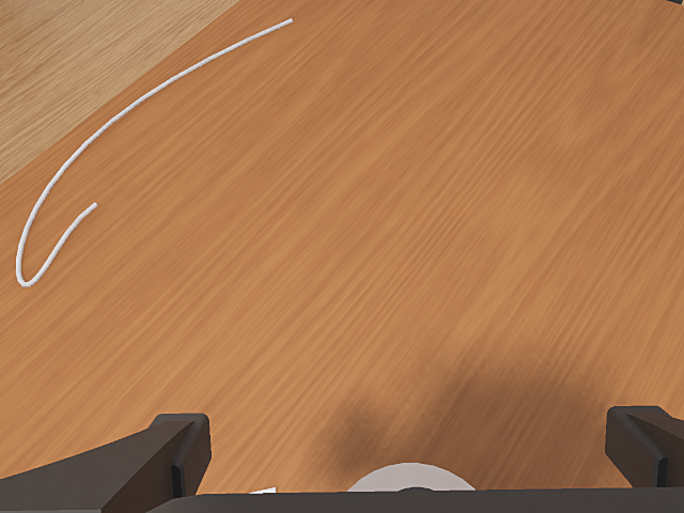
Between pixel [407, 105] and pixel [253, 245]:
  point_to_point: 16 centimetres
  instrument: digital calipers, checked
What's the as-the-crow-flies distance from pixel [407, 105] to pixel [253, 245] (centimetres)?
16 cm
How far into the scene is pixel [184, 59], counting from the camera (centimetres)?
About 49.2 cm
